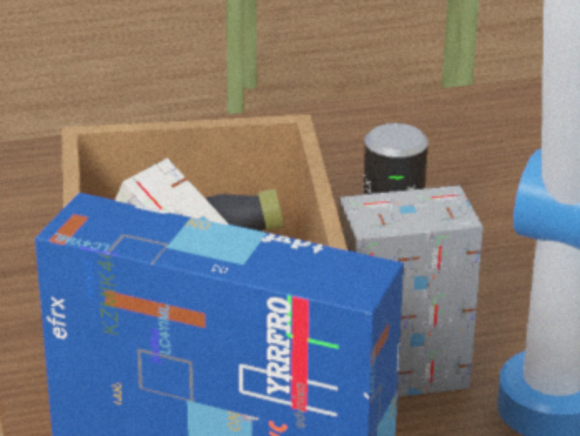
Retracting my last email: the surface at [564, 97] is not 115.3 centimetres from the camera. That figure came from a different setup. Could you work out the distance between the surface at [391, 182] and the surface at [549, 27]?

33.6 centimetres.

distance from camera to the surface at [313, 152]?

135 centimetres.

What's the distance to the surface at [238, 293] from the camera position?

94.2 centimetres.

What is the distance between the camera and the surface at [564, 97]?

115.4 centimetres.

